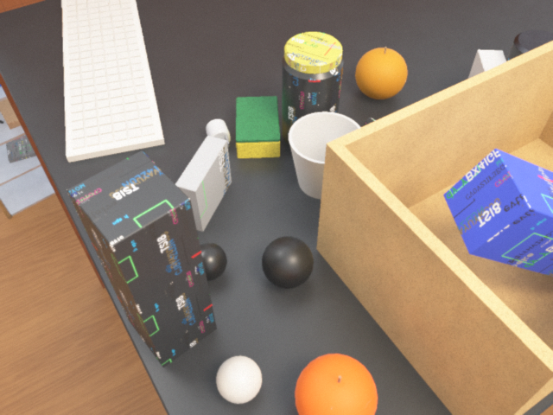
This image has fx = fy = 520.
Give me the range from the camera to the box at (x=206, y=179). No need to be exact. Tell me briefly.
60 cm.
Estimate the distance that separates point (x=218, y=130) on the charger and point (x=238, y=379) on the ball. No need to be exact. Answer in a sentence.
I'd say 35 cm.
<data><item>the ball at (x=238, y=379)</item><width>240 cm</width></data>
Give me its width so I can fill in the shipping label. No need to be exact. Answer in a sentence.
About 4 cm, going by the photo. Is 240 cm a typo?
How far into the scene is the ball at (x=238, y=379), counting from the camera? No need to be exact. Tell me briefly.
48 cm from the camera.
